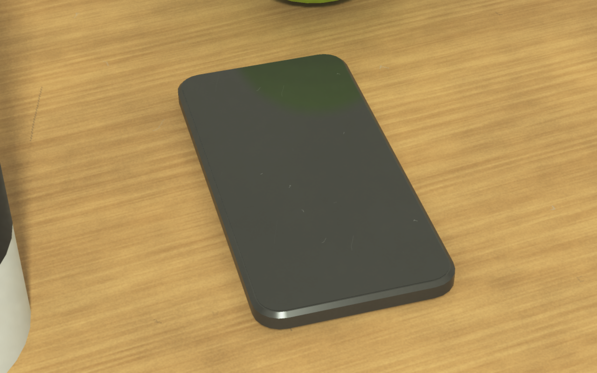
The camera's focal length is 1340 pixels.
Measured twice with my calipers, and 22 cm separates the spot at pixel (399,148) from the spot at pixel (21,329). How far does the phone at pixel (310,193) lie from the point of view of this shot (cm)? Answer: The depth is 64.6 cm.
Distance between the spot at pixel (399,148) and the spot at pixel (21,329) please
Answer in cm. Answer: Straight line: 22 cm.
